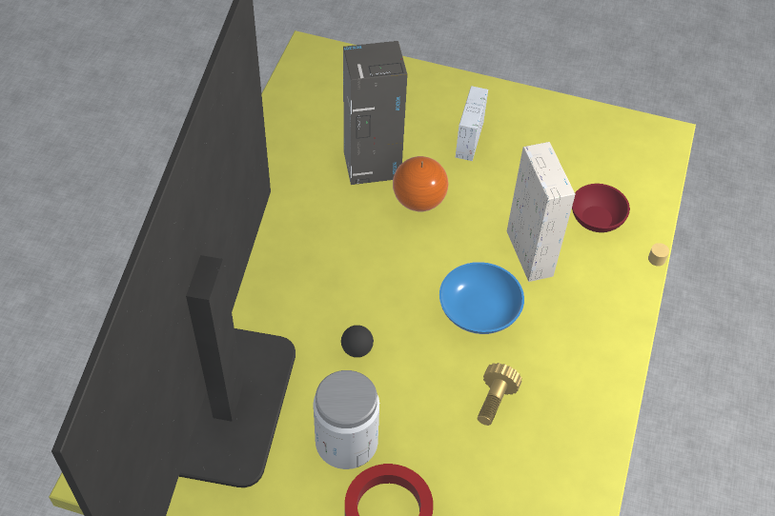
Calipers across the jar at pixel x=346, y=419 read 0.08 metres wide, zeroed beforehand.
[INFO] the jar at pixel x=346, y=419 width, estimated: 0.08 metres
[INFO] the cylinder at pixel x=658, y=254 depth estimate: 1.59 metres
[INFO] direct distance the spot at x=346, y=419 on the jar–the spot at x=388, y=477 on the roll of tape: 0.12 metres
